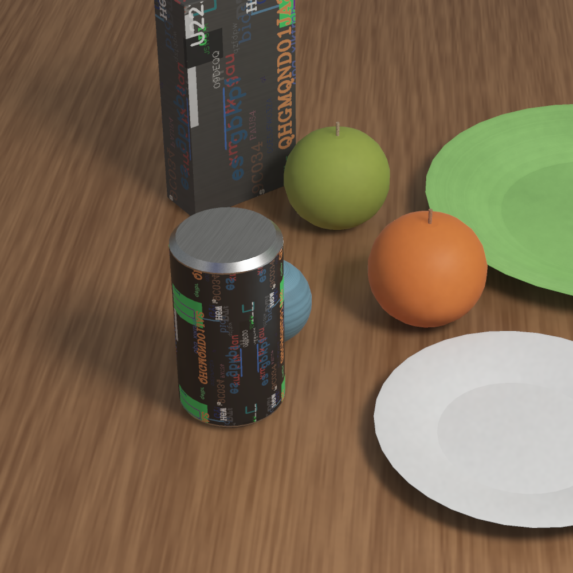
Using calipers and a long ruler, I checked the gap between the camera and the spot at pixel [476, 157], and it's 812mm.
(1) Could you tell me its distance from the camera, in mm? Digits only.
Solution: 812
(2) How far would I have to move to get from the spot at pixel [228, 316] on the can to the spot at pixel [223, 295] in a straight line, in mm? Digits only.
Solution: 11
